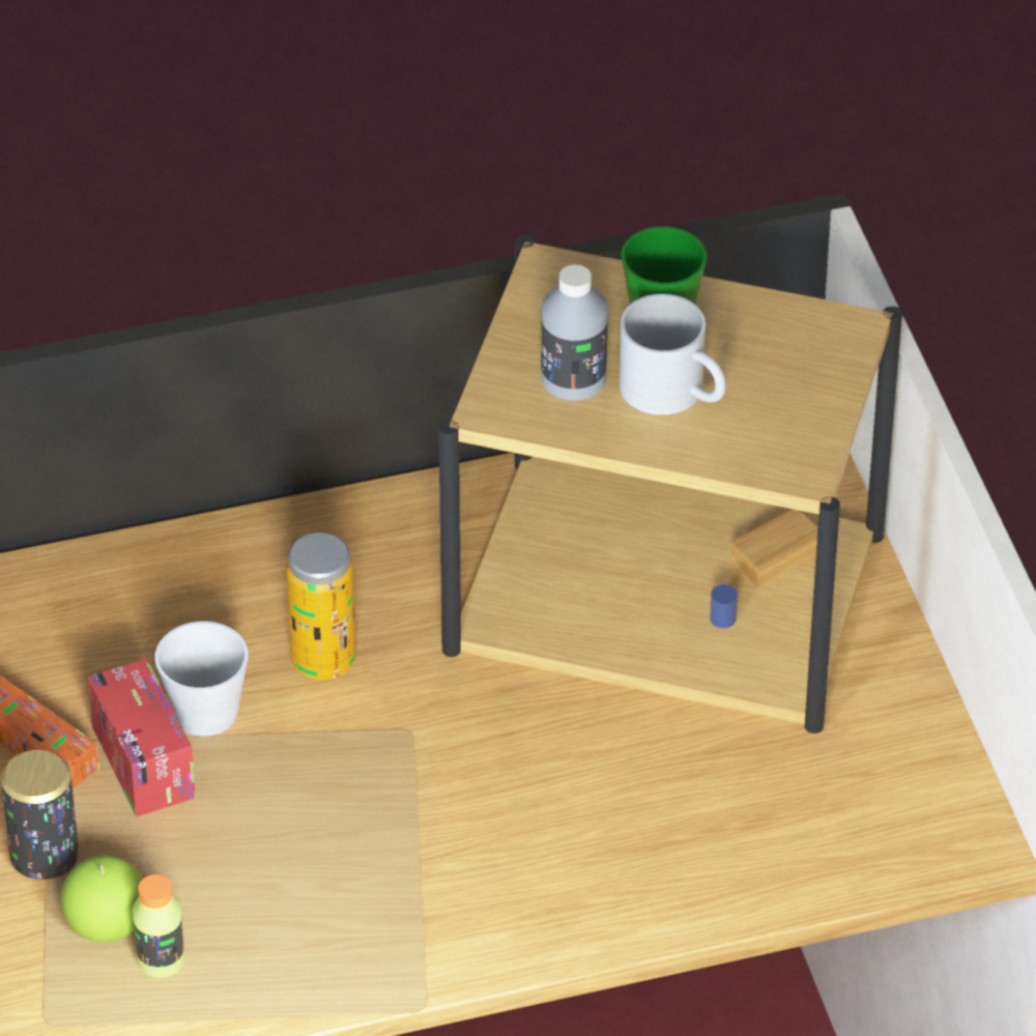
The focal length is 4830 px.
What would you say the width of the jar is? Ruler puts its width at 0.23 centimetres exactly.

About 6 centimetres, going by the photo. Is 0.23 centimetres a typo?

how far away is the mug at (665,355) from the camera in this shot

About 454 centimetres.

